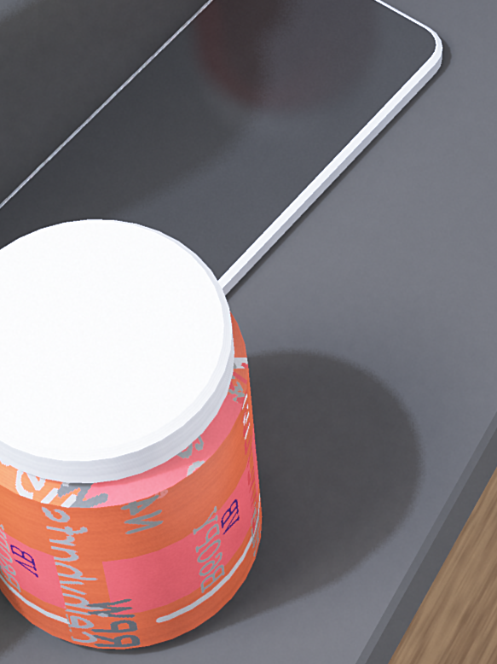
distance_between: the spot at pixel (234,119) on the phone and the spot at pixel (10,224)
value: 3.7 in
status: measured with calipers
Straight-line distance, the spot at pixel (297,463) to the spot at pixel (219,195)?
4.4 in
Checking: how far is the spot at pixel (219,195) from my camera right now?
36 in
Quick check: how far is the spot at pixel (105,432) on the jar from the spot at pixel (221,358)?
1.7 in
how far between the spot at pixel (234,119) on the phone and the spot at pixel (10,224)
3.7 in
